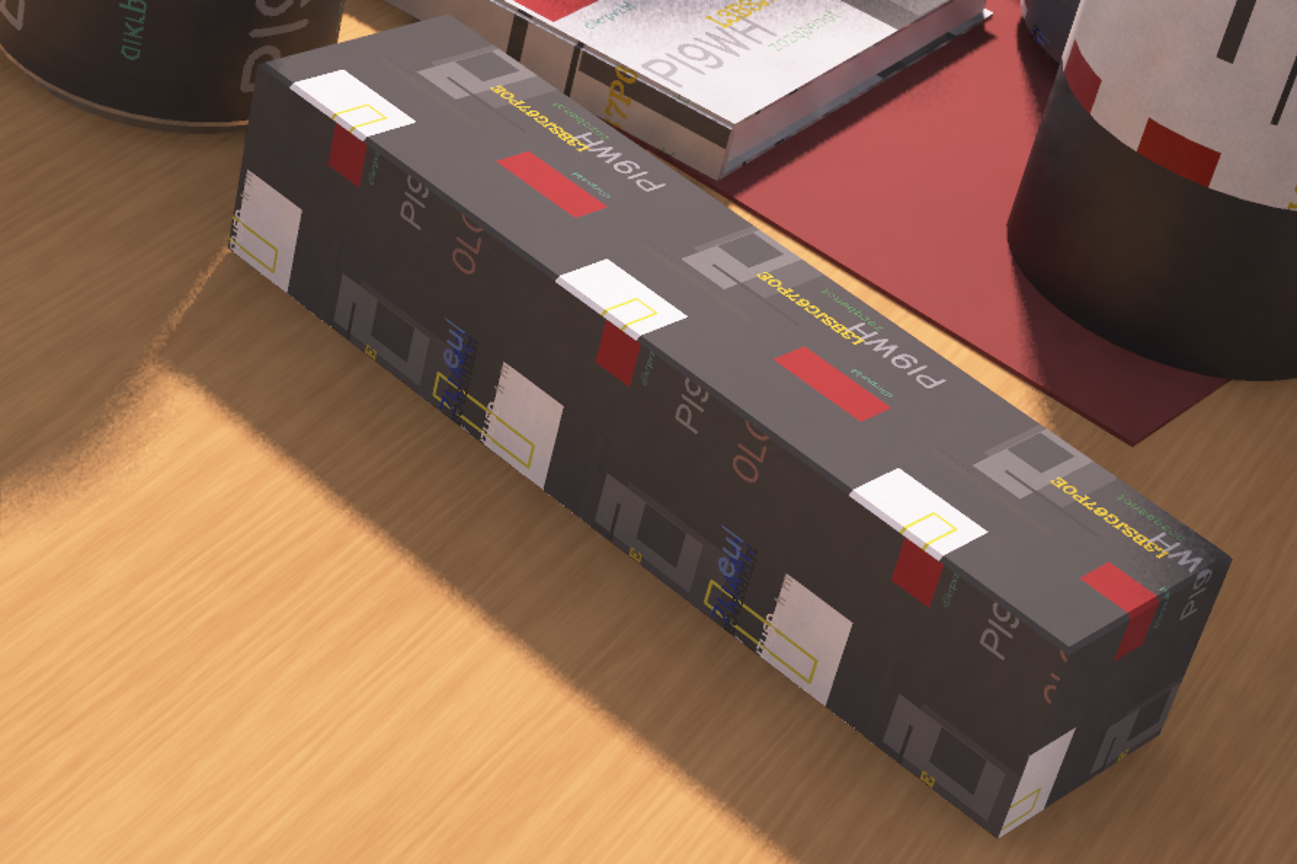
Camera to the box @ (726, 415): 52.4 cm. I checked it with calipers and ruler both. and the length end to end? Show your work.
Depth = 52.4 cm (as stated)
Edge pixels: (252, 99), (1160, 729)
Apparent size = sqrt((1160 - 252)**2 + (729 - 99)**2) = 1105 px
Focal length ~ 3080 px
Physical size = depth * apparent size / focal length = 52.4 * 1105 / 3080 = 18.8 cm
